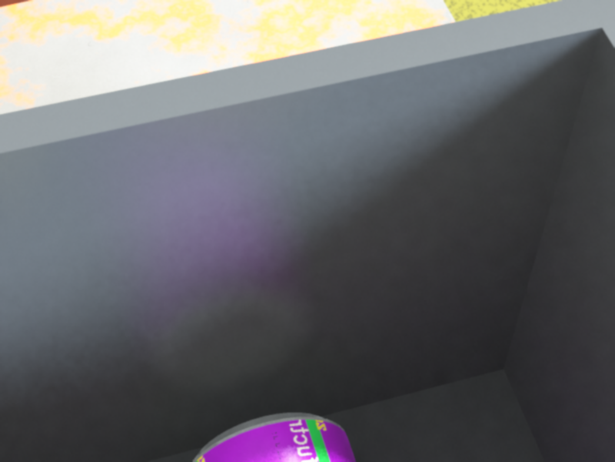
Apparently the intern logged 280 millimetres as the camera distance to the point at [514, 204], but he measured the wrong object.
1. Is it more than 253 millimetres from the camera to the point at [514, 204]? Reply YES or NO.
YES
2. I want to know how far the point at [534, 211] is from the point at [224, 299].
It's about 94 millimetres.
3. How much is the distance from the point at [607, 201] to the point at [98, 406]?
Close to 164 millimetres.
